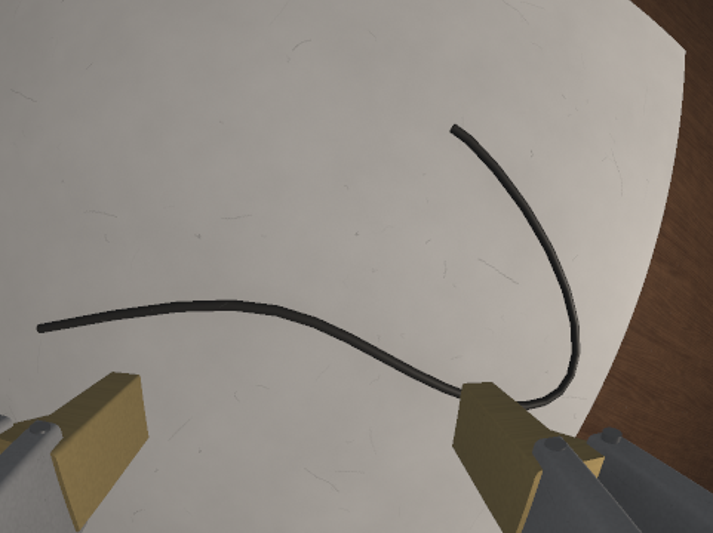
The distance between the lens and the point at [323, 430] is 20.6 cm.
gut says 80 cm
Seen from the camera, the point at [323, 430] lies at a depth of 20.6 cm.
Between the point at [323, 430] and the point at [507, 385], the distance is 10.9 cm.
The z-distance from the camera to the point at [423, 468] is 21.5 cm.
